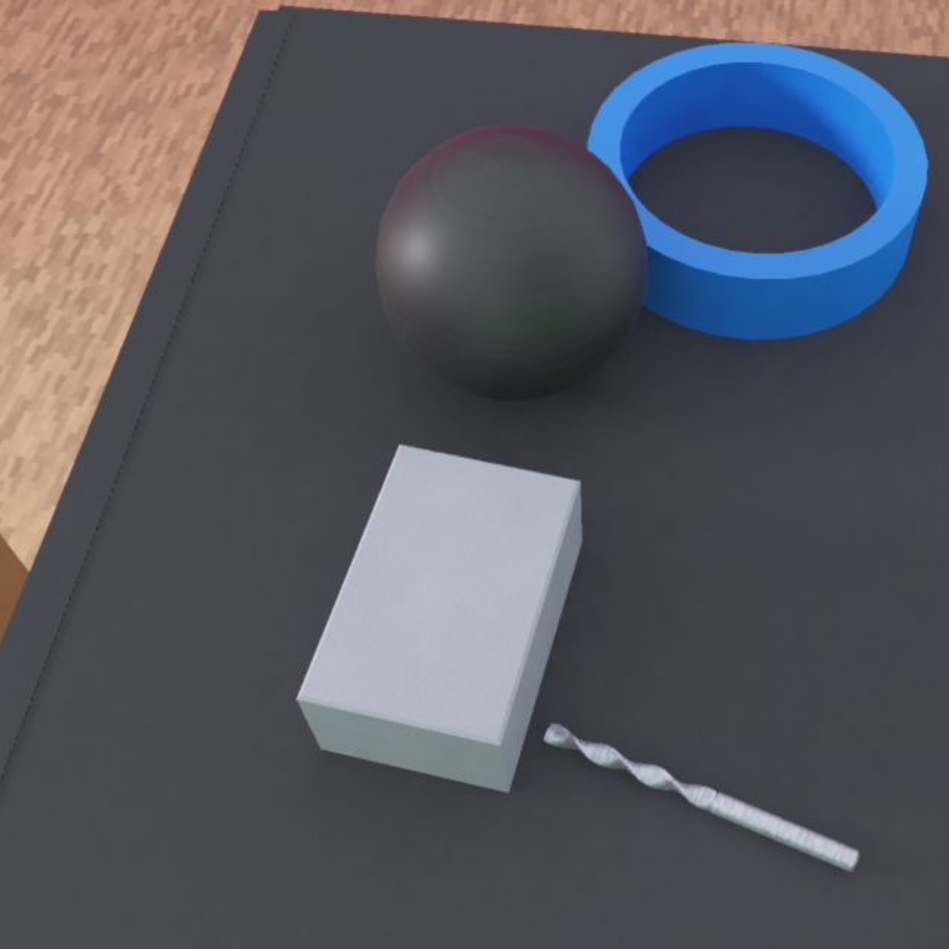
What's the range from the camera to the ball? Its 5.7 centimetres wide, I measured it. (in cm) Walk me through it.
Physical span ≈ 5.7 cm (given)
Opposite edges: (375, 262), (647, 262)
Span in pixels = 647 − 375 = 272 px
Focal length ≈ 1280 px
Distance from the camera = focal length × physical span / span in pixels = 1280 × 5.7 / 272 = 26.8 cm
